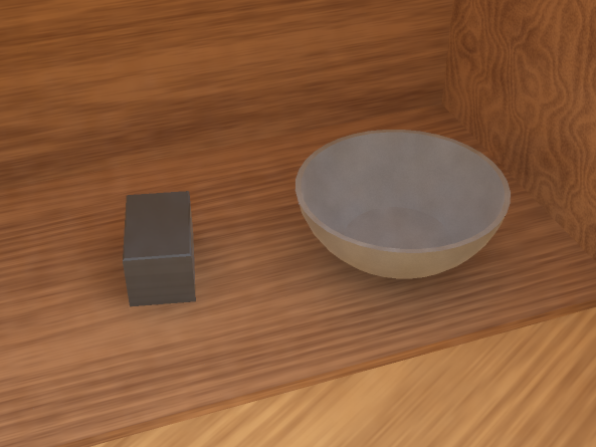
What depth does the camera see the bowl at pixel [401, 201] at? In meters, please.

0.527

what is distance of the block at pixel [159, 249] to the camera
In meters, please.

0.452

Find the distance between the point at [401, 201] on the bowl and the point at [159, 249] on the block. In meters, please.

0.151

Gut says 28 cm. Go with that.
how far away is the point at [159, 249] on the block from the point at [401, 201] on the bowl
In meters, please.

0.151

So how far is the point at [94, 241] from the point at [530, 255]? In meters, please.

0.24

